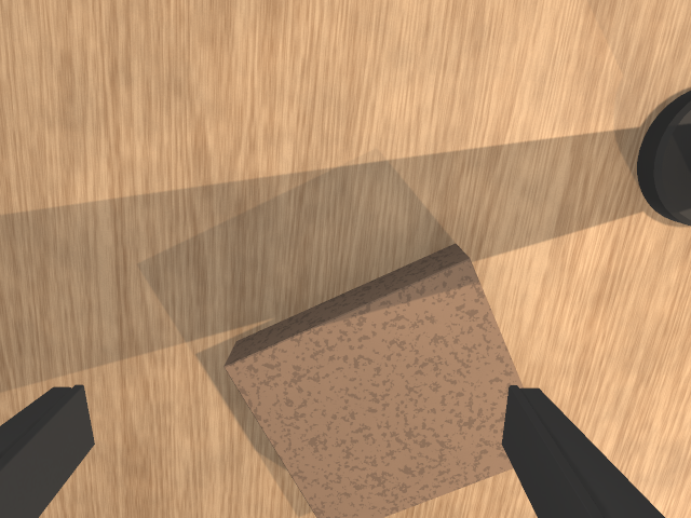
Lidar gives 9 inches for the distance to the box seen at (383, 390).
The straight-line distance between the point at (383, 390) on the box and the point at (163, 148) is 6 inches.
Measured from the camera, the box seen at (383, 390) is 9 inches away.
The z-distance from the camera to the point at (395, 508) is 10 inches.
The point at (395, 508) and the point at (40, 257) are 9 inches apart.
